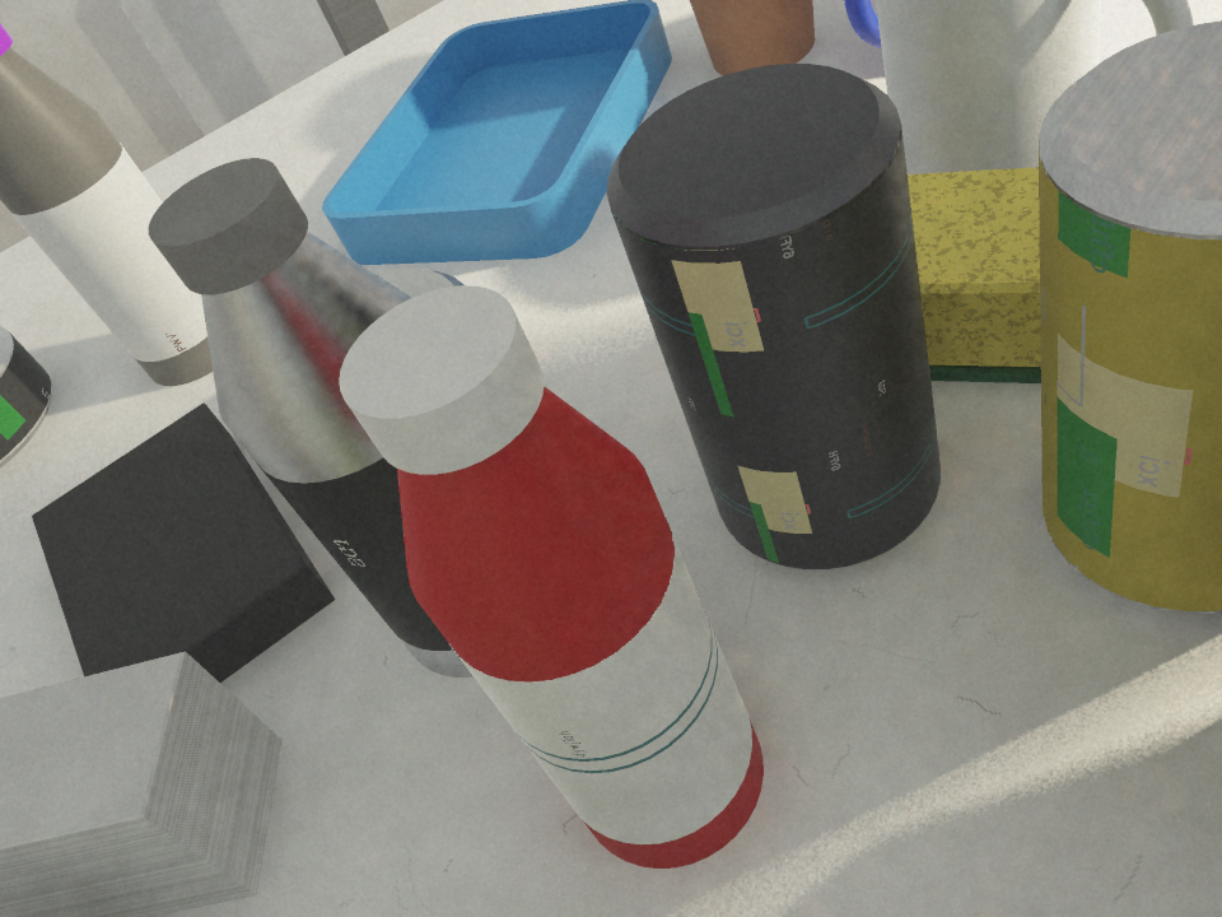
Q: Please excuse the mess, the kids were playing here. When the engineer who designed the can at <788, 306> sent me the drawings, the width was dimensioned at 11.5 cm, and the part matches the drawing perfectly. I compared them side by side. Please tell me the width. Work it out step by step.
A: Actual size ≈ 11.5 cm (your figure)
So the width is 11.5 cm.
